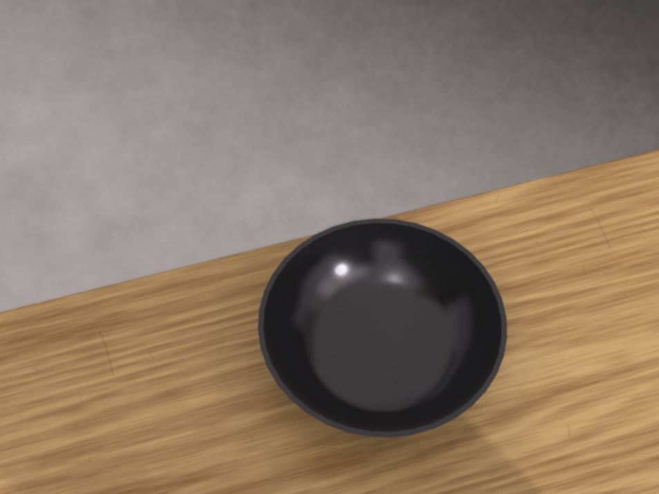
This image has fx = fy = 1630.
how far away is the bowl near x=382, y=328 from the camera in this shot approx. 91.9 cm
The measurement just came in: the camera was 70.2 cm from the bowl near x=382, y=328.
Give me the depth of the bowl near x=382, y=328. 70.2 cm
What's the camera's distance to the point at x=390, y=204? approx. 159.3 cm
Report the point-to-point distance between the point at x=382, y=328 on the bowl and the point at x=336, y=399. approx. 4 cm
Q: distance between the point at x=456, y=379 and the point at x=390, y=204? approx. 91.4 cm
